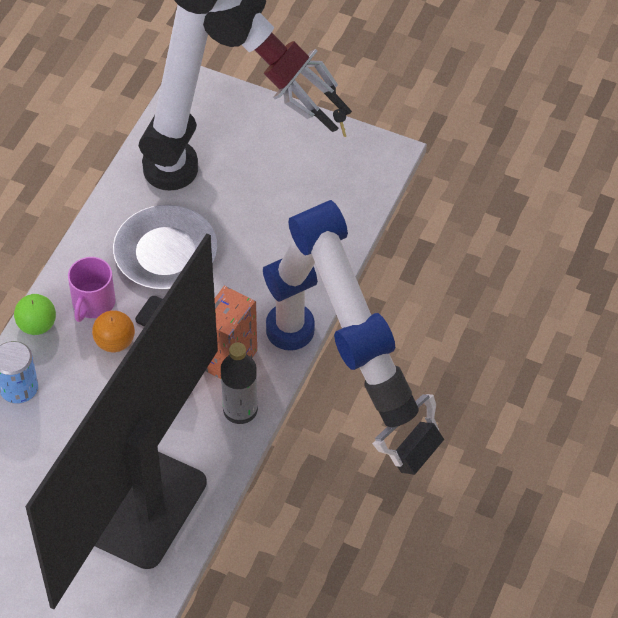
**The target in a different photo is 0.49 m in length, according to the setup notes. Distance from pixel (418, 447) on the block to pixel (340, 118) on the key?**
The distance from pixel (340, 118) on the key to pixel (418, 447) on the block is 0.68 m.

